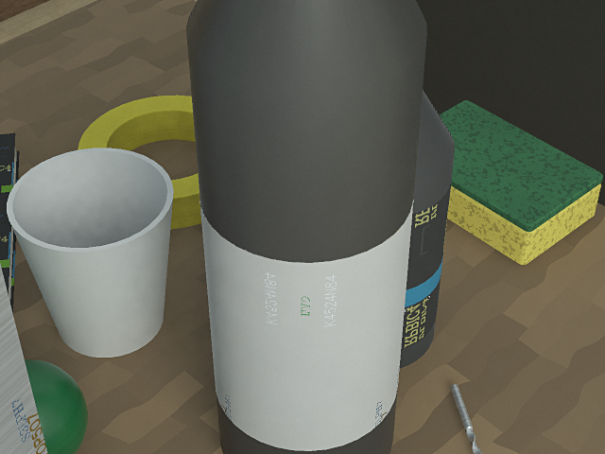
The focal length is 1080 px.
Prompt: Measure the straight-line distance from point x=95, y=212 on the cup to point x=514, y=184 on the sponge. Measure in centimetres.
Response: 24.6 cm.

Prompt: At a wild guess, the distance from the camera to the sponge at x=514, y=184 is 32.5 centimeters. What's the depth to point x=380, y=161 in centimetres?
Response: 39.1 cm.

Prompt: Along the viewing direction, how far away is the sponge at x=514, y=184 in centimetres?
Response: 64.4 cm.

